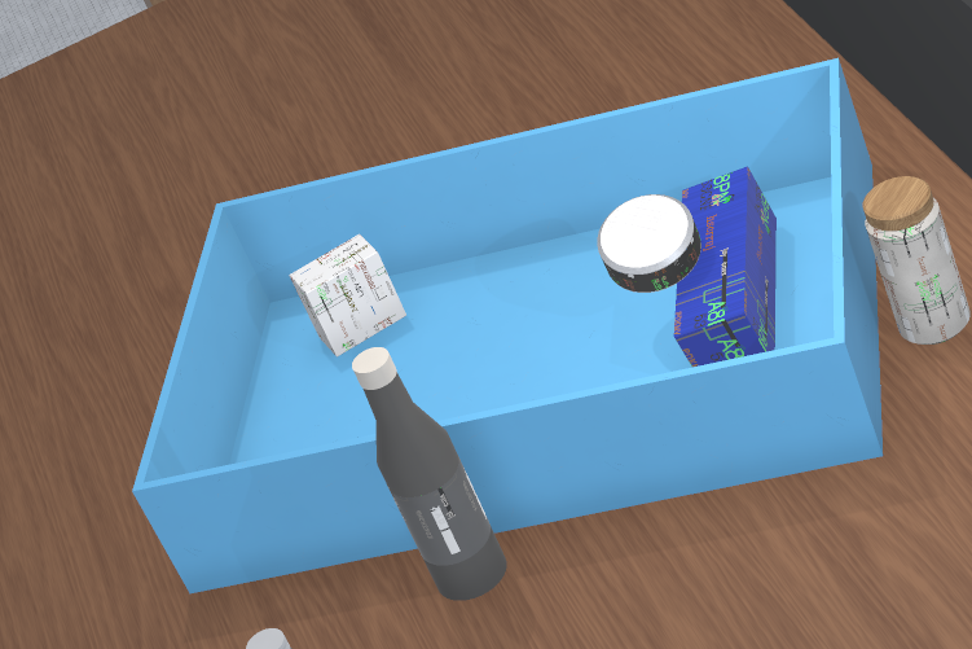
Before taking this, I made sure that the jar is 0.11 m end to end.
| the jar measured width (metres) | 0.05 |
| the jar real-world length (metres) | 0.11 |
